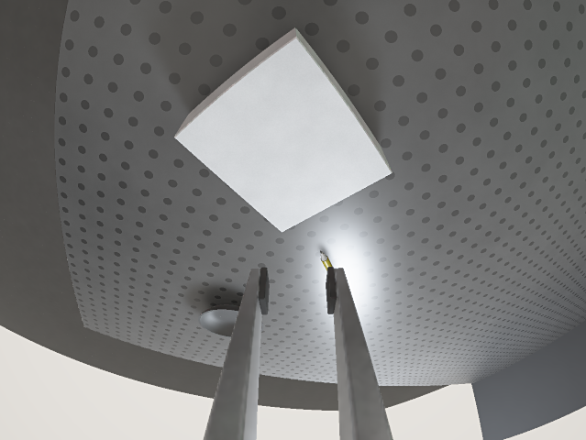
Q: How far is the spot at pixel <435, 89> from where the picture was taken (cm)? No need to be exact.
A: 20 cm
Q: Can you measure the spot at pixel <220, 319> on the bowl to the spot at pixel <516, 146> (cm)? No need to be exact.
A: 46 cm
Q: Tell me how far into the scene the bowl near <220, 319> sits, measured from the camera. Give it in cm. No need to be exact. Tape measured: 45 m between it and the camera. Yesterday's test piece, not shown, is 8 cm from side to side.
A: Roughly 45 cm. The 45 m figure must have the wrong number or unit.
